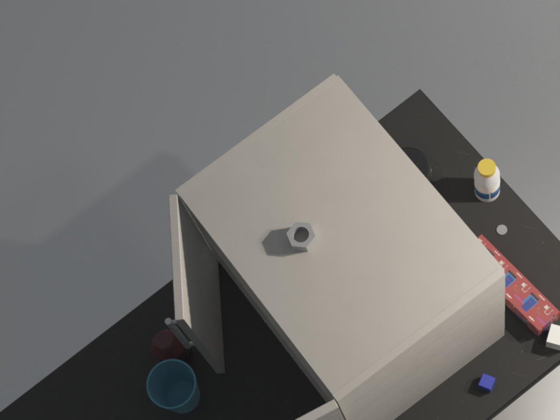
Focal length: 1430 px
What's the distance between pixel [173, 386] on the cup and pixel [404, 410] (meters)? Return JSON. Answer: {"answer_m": 0.4}
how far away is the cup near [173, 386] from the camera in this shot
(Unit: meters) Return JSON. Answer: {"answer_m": 2.48}
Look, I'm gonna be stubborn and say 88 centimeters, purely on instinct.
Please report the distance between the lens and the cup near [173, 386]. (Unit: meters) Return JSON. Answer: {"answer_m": 2.48}
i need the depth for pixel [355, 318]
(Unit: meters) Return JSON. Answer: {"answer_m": 2.12}
